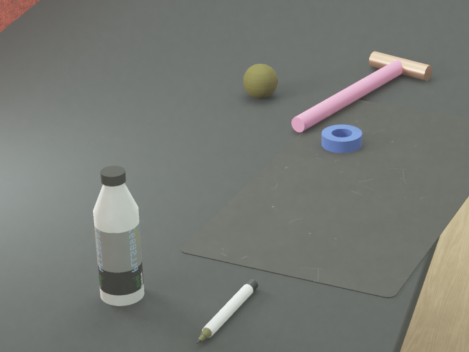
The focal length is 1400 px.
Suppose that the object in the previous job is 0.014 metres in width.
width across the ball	0.05 metres
